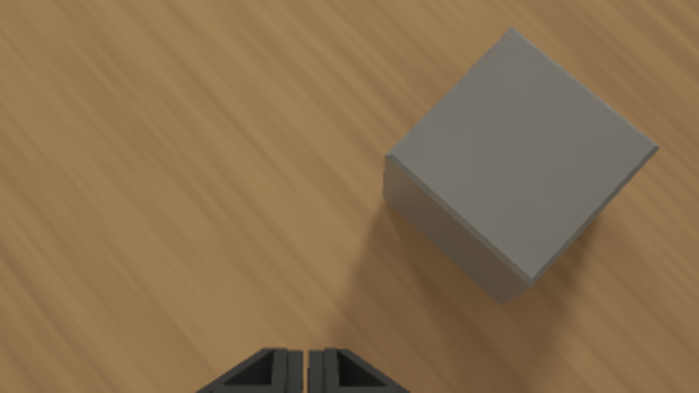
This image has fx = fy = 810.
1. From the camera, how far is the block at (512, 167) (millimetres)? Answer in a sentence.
The camera is 201 millimetres from the block at (512, 167).
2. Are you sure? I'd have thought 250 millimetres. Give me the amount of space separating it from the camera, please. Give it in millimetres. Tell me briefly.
201 millimetres, roughly.
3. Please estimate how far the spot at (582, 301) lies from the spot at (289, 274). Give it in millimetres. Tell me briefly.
87 millimetres or so.
